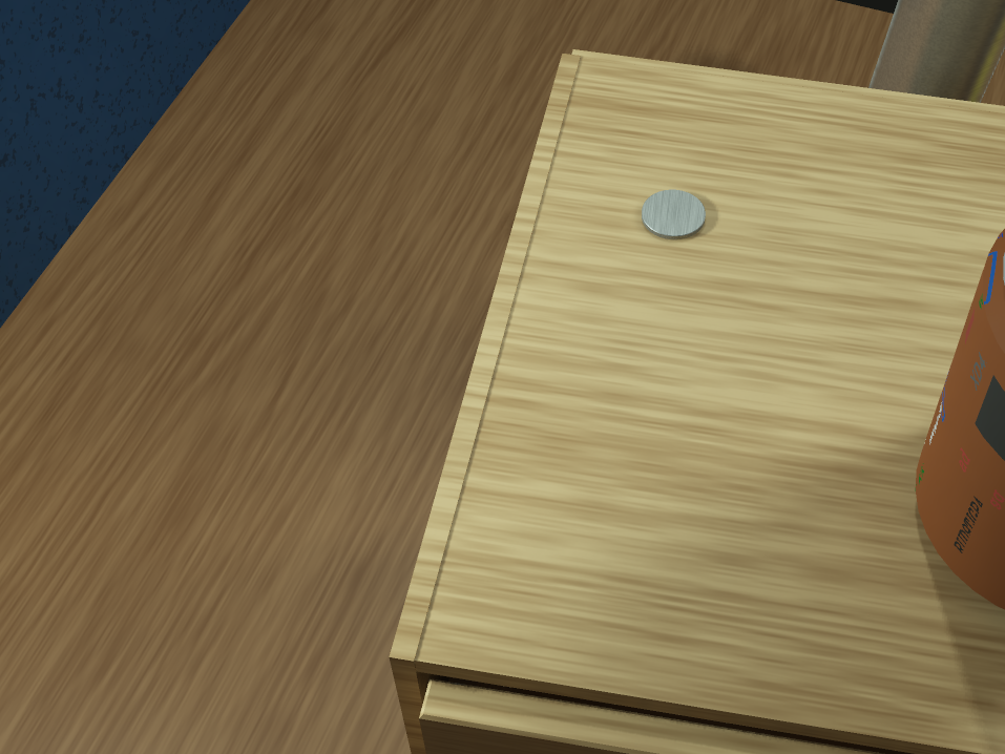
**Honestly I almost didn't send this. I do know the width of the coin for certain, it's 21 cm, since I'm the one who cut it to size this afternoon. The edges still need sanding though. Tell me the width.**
It looks closer to 21 millimetres, so I'd double-check that 21 cm.

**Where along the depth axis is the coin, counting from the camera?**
I'd say 490 millimetres.

